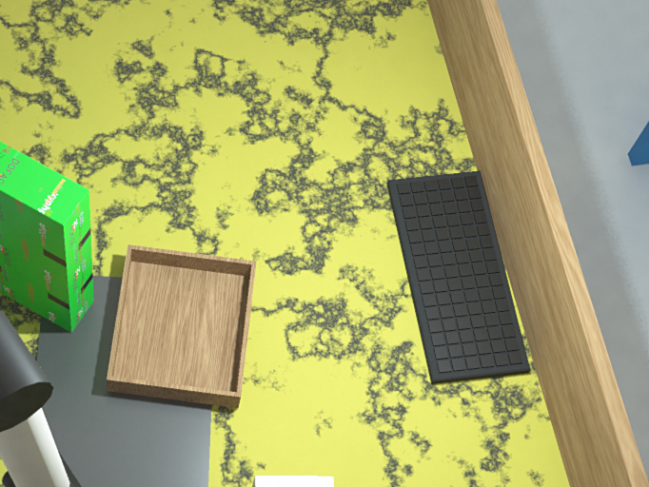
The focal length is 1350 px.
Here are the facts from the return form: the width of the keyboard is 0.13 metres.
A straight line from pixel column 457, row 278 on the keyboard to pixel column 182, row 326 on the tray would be 0.37 metres long.
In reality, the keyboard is 0.13 metres wide.
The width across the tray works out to 0.17 metres.
